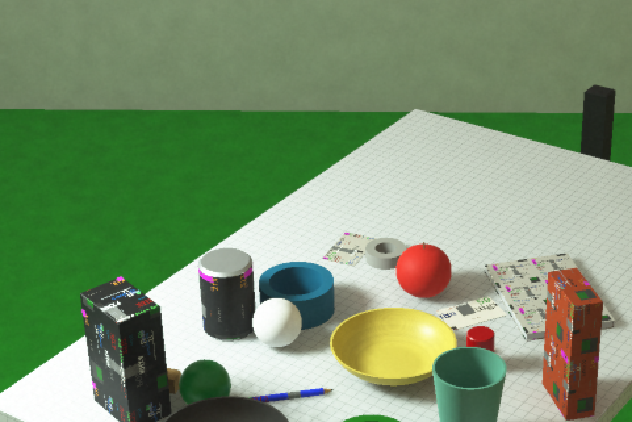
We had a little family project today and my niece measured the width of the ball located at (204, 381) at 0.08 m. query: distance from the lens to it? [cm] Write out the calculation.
Actual span = 8.0 cm (given)
Edge pixels: (179, 384), (227, 375)
Span in the image = sqrt((227 - 179)**2 + (384 - 375)**2) = 49 px
Focal length ~ 1530 px
Distance = focal length * actual span / span in the image = 1530 * 8.0 / 49 = 249.8 cm
